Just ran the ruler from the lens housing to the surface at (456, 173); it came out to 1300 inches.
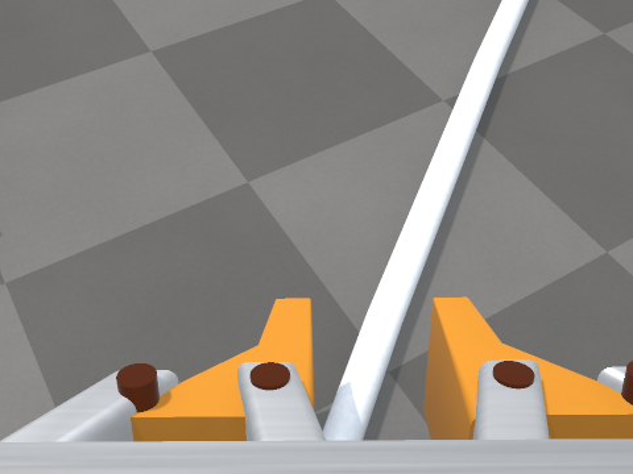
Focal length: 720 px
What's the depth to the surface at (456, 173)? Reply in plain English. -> 1300 inches can't be right. It looks like about 5.5 inches.
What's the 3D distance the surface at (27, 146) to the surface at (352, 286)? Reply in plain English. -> 3 inches or so.
